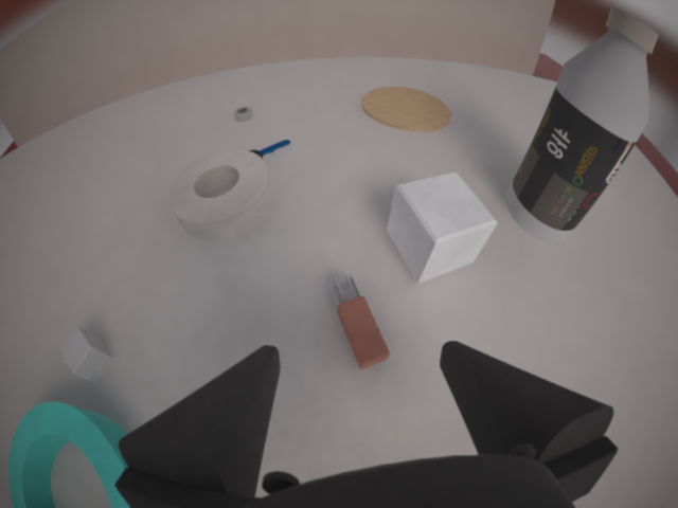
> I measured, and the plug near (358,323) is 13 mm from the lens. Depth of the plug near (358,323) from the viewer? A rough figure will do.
I think there's been a mix-up: it looks like 13cm, not 13 mm.
